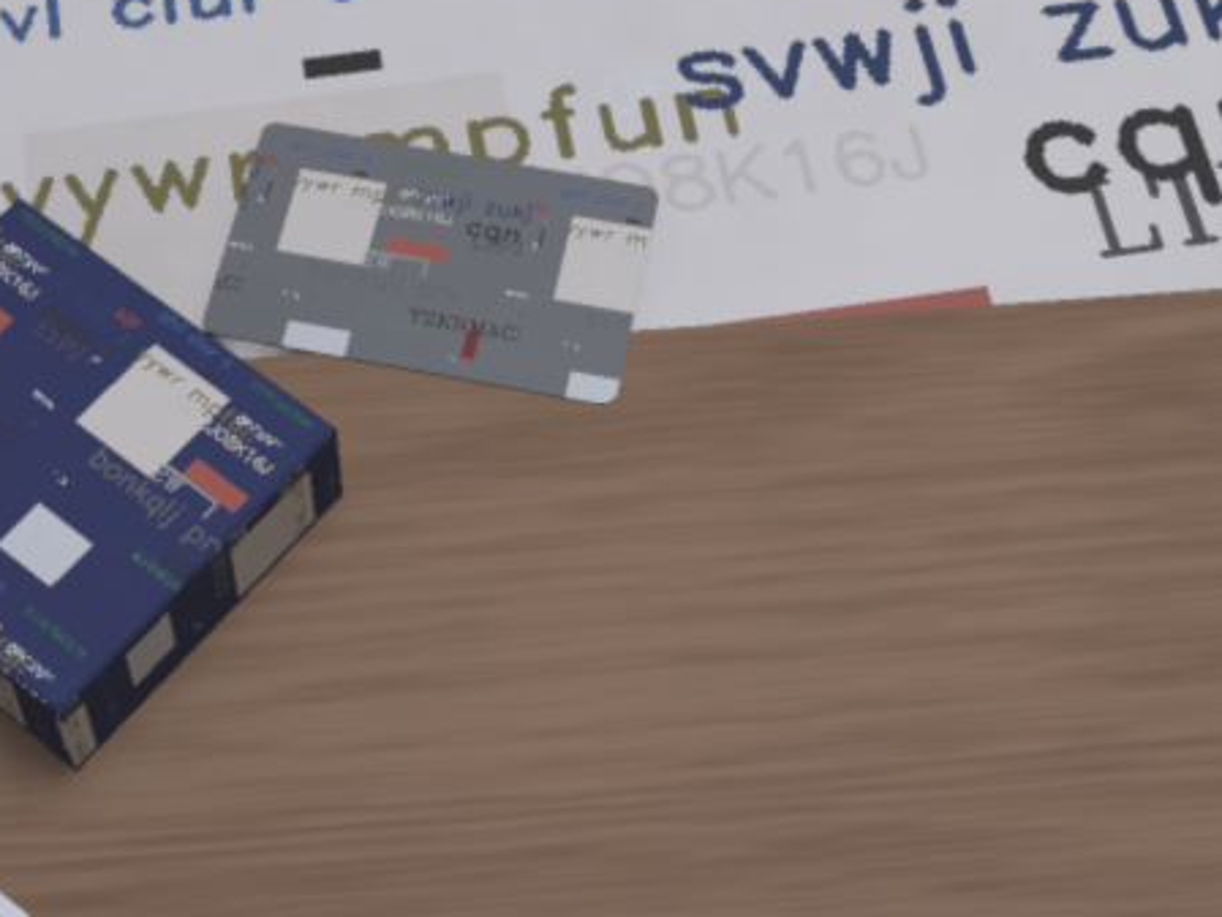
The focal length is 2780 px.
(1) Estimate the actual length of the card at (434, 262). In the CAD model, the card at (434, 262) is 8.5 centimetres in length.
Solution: No need to estimate: it's 8.5 centimetres.
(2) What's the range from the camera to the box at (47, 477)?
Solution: The depth is 51.6 centimetres.
